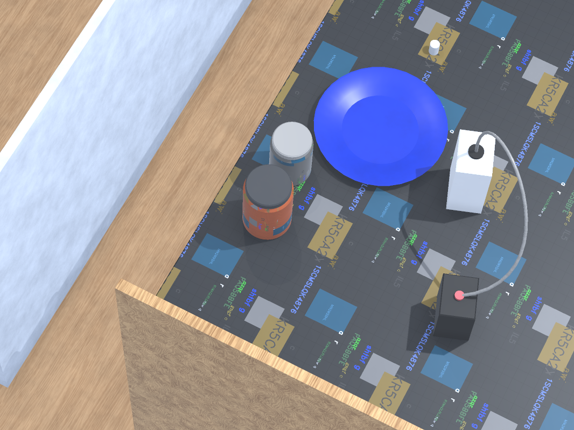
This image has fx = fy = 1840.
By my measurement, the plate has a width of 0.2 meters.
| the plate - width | 0.2 meters. |
